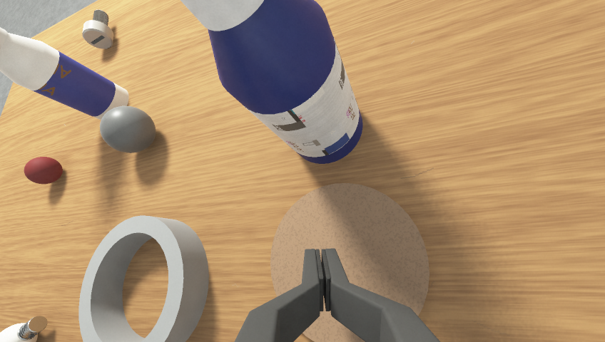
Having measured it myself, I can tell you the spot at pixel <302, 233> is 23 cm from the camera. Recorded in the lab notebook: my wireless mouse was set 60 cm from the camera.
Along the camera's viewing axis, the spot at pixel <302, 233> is 23 cm out.
